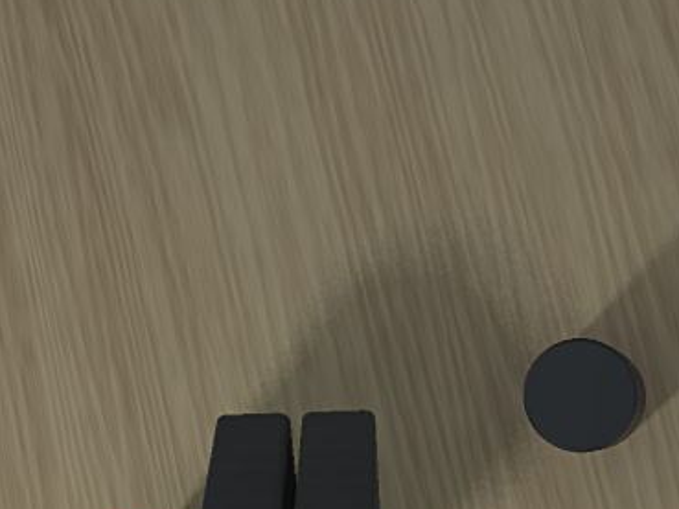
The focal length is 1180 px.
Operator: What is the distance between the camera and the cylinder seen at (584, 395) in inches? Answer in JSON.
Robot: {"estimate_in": 15.7}
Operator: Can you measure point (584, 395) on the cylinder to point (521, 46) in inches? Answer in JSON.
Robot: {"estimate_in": 5.7}
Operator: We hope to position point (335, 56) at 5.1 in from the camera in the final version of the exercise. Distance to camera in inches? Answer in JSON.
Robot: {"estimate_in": 19.2}
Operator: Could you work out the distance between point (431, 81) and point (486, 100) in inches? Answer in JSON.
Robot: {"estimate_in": 1}
